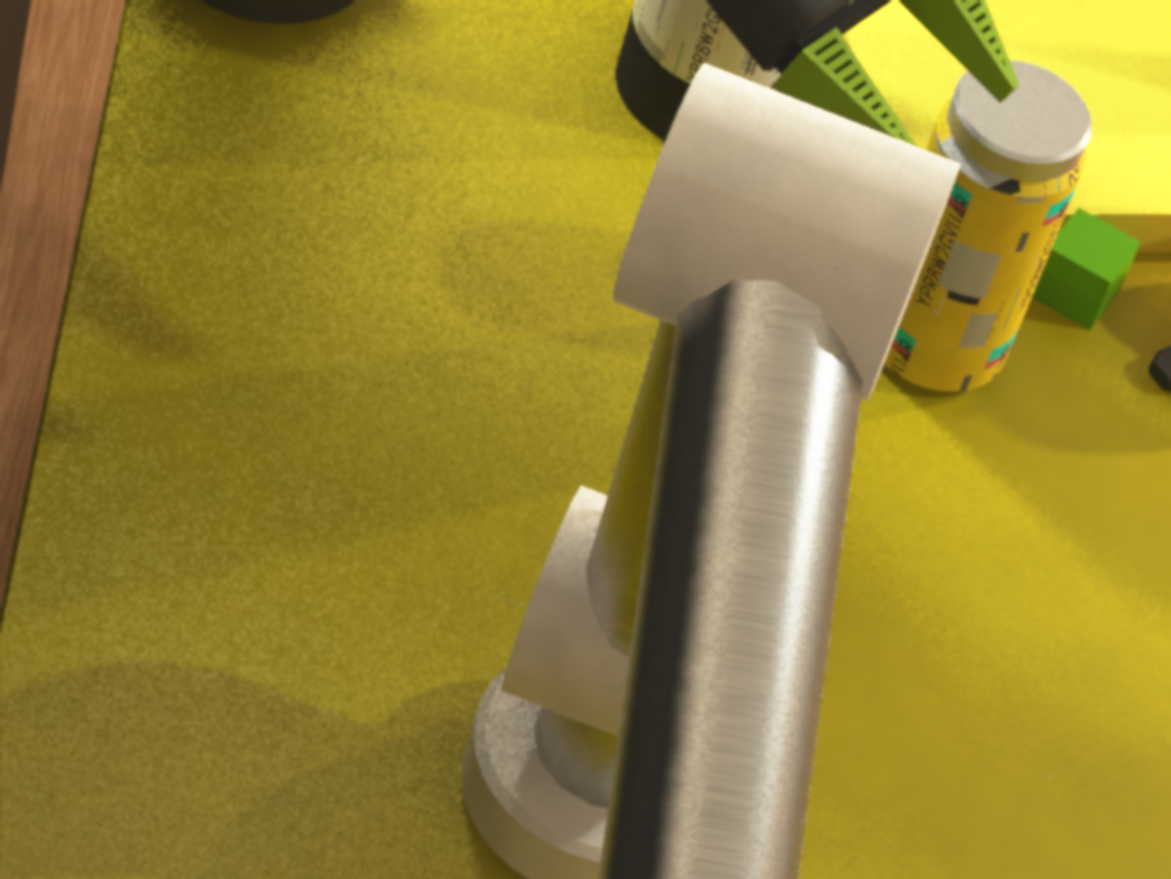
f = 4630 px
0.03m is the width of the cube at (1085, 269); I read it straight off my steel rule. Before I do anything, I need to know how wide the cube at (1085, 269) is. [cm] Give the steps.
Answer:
Real span ≈ 3.0 cm (your figure)
So the width is 3.0 cm.
